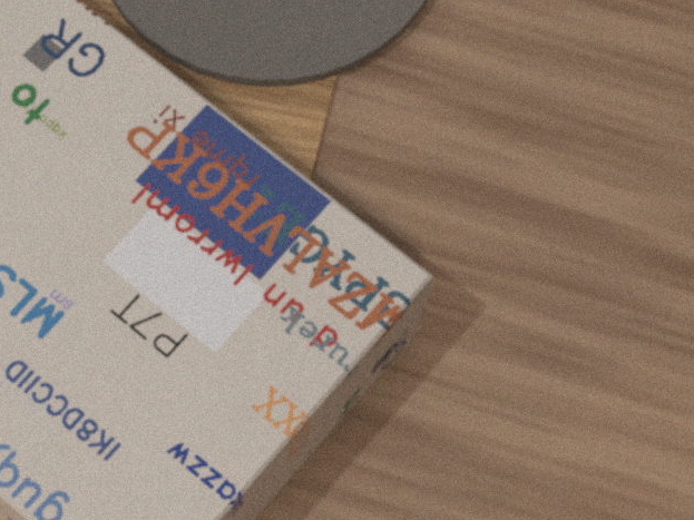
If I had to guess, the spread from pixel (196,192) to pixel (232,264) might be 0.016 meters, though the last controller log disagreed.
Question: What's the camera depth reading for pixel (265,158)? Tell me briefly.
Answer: About 0.449 meters.

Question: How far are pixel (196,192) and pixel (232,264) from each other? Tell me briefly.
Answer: Somewhere around 0.019 meters.

